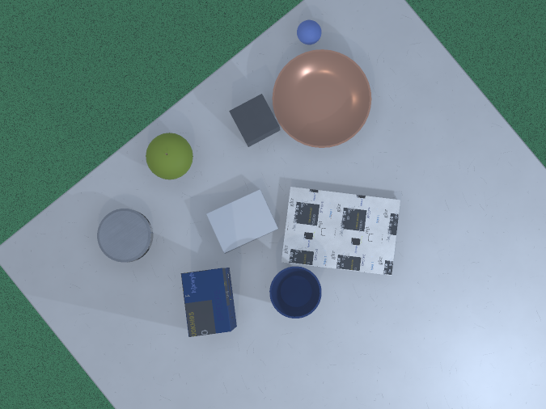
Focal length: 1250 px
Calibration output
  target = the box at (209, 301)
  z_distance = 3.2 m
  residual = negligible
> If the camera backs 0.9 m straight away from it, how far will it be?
Going by the figure you gave, it's 4.1 m.
